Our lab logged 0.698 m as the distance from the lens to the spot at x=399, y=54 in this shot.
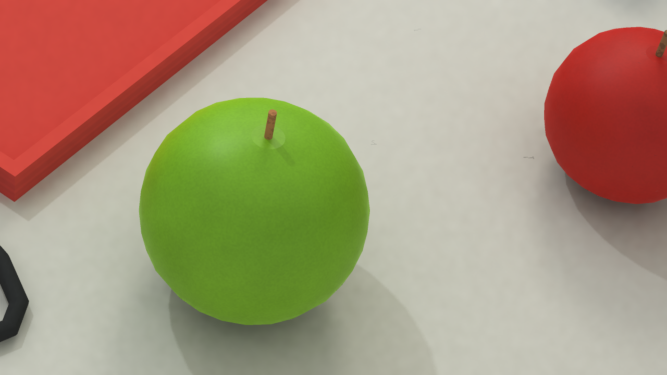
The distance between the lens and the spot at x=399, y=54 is 0.698 m.
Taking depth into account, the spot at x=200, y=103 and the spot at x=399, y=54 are 0.094 m apart.
